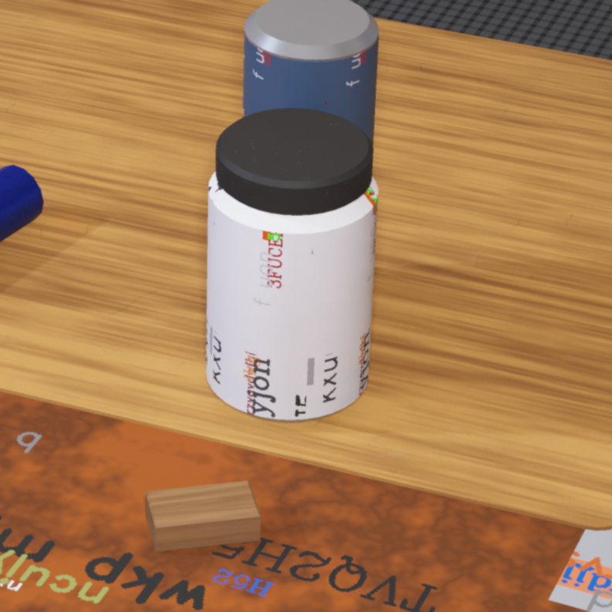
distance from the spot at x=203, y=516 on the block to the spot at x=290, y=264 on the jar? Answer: The straight-line distance between the spot at x=203, y=516 on the block and the spot at x=290, y=264 on the jar is 10.1 cm.
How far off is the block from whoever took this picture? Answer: The z-distance from the camera to the block is 97.4 cm.
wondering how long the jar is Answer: The longest visible dimension of the jar is 12.2 cm.
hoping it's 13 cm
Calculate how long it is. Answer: Along its longest axis, the jar measures 12.2 cm.
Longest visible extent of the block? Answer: The true length of the block, not its pixel size, is 4.1 cm.
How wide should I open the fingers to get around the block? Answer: The true width of the block is 2.4 cm.
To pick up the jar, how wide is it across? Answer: The width of the jar is 6.4 cm.
